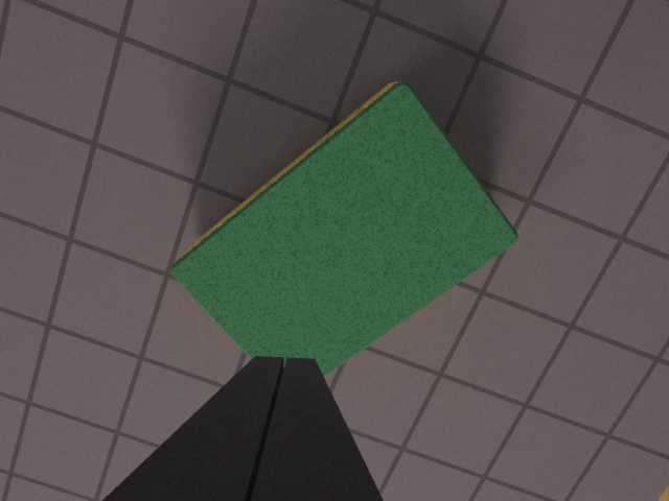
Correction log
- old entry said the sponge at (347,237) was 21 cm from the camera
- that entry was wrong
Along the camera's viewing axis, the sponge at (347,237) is 18 cm out.
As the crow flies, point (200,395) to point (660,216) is 21 cm.
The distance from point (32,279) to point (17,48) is 9 cm.
